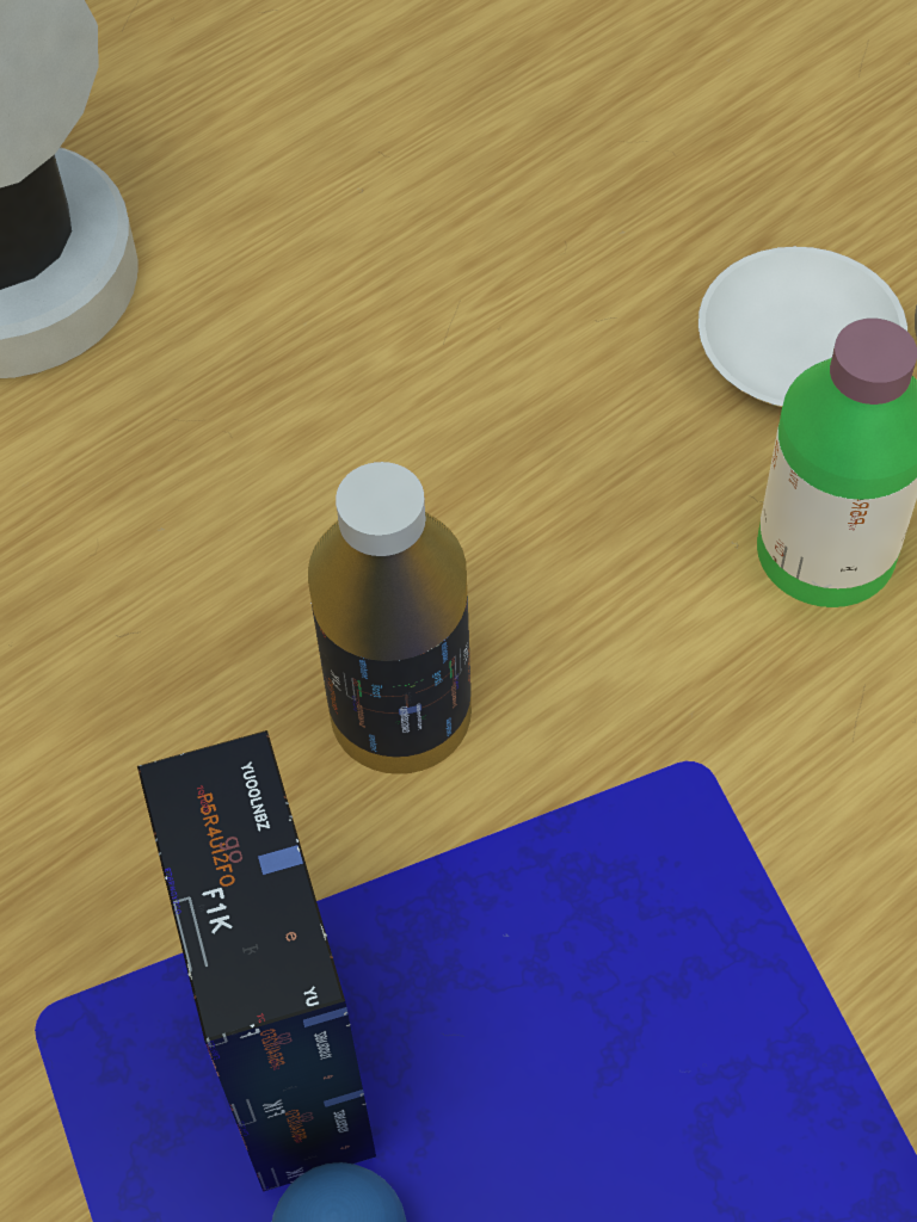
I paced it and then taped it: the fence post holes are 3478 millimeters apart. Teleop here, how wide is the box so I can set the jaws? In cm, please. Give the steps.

Distance ~ 58.6 cm
Edge pixels: (190, 981), (328, 942)
Apparent span = sqrt((328 - 190)**2 + (981 - 942)**2) = 143 px
Focal length ~ 2010 px
Physical span = distance * apparent span / focal length = 58.6 * 143 / 2010 = 4.2 cm
